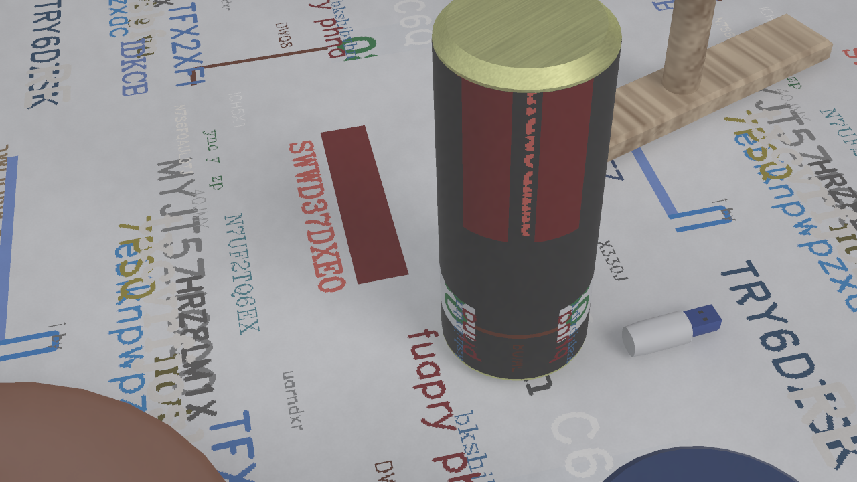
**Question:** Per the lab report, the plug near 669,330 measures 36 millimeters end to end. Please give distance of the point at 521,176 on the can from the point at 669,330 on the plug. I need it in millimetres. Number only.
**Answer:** 106

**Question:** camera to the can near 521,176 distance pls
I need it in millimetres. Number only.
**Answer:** 295

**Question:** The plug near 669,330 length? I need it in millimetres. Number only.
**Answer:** 36

